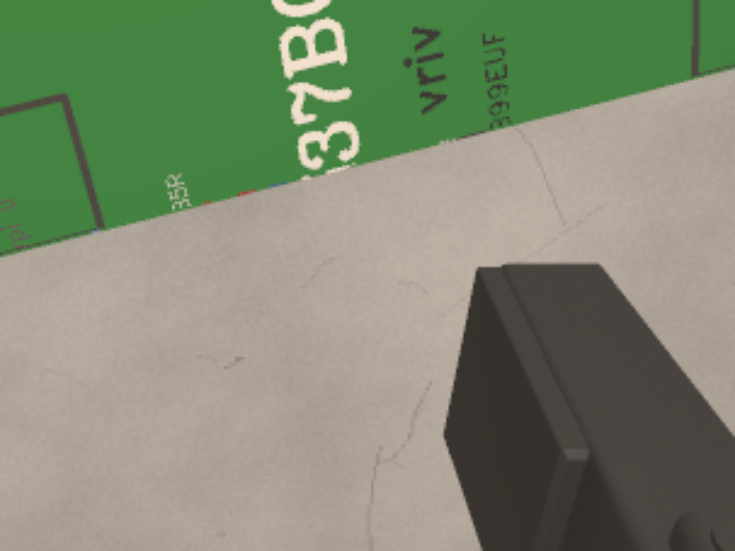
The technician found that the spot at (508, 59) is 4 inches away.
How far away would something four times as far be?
16 inches.
